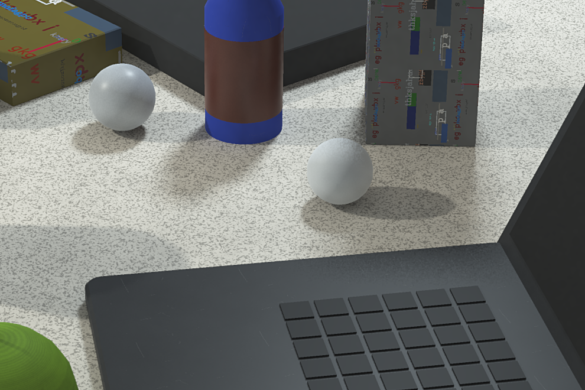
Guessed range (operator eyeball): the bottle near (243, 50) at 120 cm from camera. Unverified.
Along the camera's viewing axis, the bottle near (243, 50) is 128 cm out.
